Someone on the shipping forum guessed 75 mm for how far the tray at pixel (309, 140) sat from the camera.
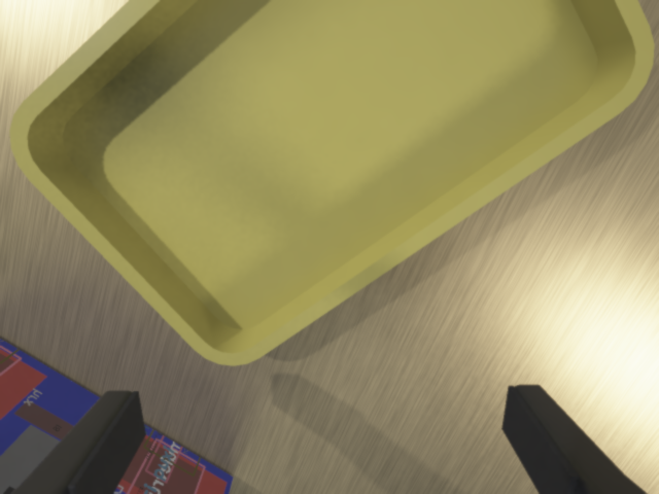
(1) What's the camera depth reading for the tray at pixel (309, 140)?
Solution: 93 mm.
